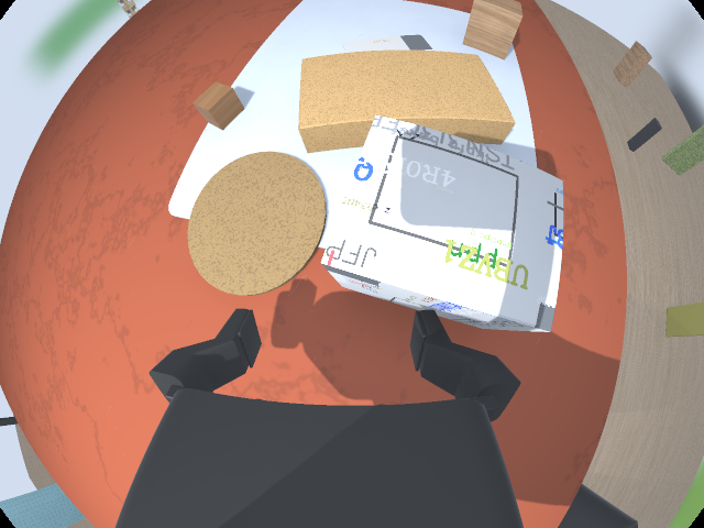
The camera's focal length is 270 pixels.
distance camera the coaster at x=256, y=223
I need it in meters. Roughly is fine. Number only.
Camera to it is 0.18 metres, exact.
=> 0.18
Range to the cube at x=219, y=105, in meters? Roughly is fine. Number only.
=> 0.18
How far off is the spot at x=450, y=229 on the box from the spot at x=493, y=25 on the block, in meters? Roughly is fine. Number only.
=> 0.28
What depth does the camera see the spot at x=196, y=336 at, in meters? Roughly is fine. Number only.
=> 0.17
